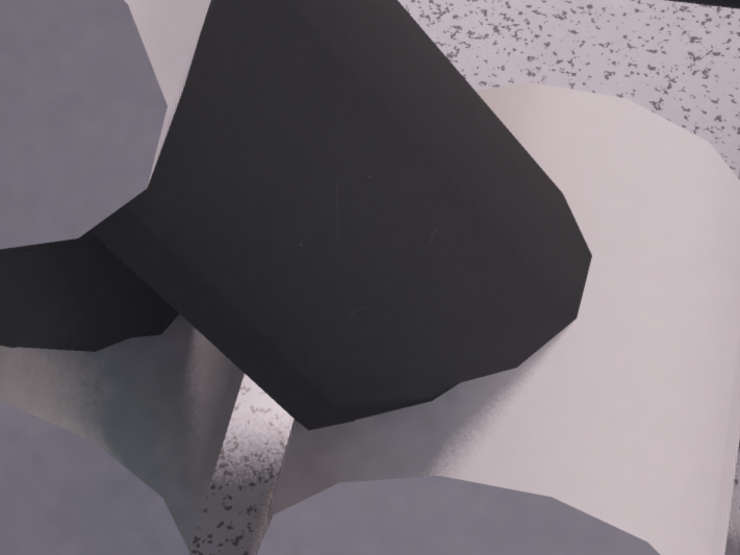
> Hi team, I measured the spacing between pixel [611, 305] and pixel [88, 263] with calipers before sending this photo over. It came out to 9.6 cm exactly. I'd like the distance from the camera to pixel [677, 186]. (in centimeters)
40.5
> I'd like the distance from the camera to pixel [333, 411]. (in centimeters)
37.4
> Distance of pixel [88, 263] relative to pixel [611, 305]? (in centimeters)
9.6
